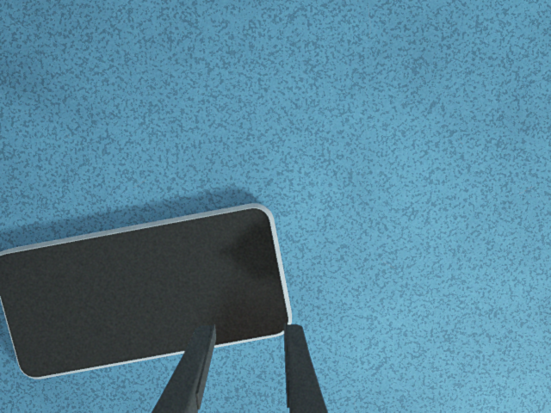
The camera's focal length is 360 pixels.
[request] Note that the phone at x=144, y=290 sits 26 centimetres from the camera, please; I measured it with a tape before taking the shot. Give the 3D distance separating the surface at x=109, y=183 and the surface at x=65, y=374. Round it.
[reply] Around 15 centimetres
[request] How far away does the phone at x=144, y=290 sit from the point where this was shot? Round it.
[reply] 26 centimetres
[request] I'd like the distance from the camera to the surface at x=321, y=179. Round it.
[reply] Around 26 centimetres
